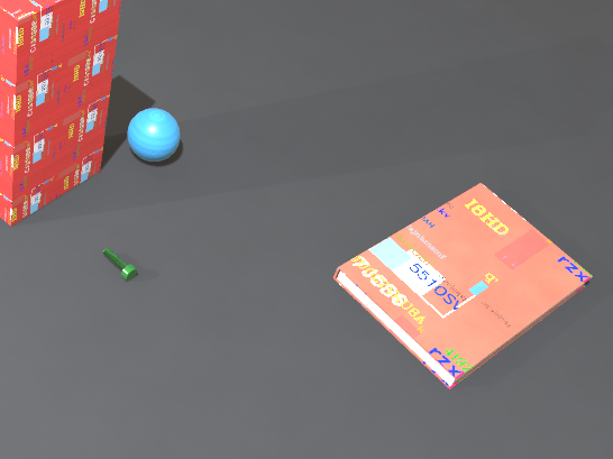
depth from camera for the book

790mm

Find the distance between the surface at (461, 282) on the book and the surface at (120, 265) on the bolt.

269mm

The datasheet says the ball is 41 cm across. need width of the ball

It looks closer to 41mm, so I'd double-check that 41 cm.

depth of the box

661mm

